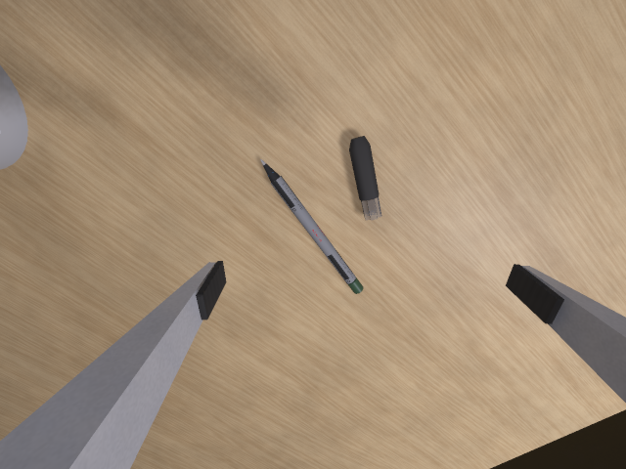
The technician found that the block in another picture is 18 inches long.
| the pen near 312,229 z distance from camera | 8 inches. |
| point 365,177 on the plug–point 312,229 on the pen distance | 2 inches. |
